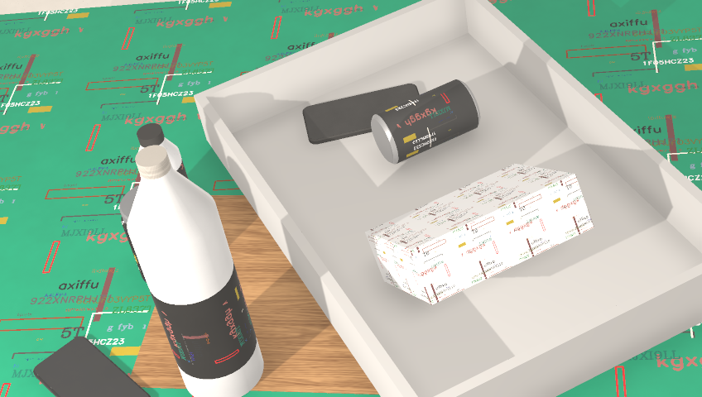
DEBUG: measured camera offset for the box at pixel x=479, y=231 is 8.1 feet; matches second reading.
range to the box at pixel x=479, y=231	8.1 feet
